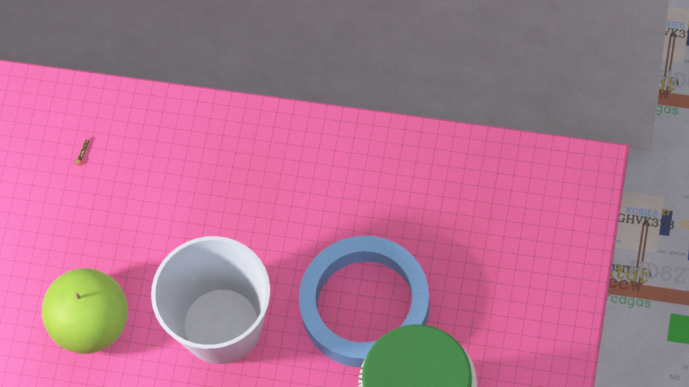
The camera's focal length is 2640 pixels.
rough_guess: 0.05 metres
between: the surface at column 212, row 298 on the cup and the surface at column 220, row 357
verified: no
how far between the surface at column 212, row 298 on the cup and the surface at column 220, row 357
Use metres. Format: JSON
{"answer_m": 0.07}
